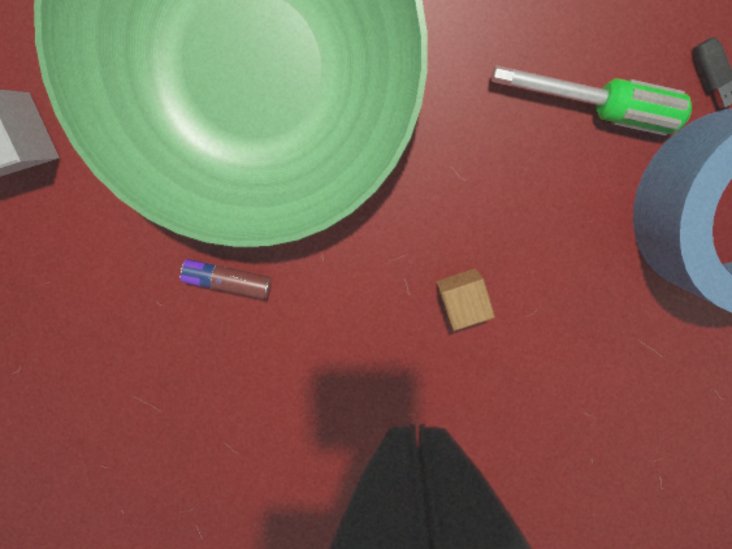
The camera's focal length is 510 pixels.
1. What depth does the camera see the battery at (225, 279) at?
Relative to the camera, the battery at (225, 279) sits at a depth of 299 millimeters.
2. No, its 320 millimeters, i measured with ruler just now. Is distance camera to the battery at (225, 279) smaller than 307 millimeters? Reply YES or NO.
NO
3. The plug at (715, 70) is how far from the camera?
The depth of the plug at (715, 70) is 290 millimeters.
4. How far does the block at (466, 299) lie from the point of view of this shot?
The camera sees the block at (466, 299) at a depth of 311 millimeters.
